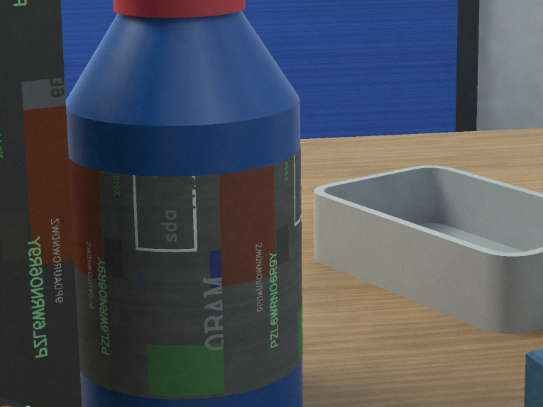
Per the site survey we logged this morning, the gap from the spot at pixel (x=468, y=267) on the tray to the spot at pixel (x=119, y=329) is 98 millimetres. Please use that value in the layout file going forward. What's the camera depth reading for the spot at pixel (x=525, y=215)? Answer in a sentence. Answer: The range from the camera to the spot at pixel (x=525, y=215) is 366 millimetres.
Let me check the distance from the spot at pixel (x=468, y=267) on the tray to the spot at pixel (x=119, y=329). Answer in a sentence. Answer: The spot at pixel (x=468, y=267) on the tray and the spot at pixel (x=119, y=329) are 98 millimetres apart.
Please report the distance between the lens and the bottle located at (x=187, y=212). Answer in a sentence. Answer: The camera sees the bottle located at (x=187, y=212) at a depth of 247 millimetres.
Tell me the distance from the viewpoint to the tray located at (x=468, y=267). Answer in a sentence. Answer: The camera sees the tray located at (x=468, y=267) at a depth of 321 millimetres.
